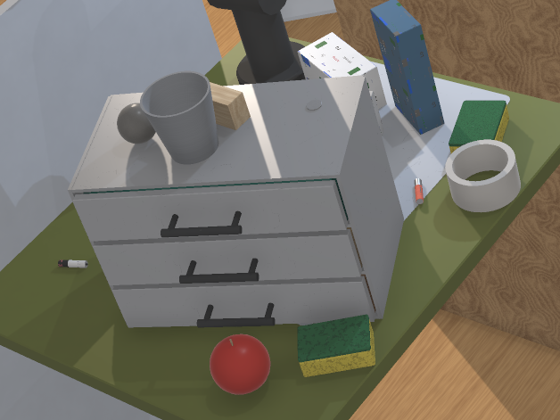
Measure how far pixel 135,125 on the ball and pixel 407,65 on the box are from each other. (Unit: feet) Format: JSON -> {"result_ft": 1.4}
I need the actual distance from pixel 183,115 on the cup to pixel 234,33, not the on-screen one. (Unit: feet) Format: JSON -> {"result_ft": 7.5}
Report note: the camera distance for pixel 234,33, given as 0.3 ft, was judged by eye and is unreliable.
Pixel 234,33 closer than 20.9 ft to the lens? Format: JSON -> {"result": true}
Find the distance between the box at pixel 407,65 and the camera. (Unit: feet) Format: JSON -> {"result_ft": 7.5}
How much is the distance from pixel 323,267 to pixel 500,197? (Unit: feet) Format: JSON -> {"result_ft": 1}
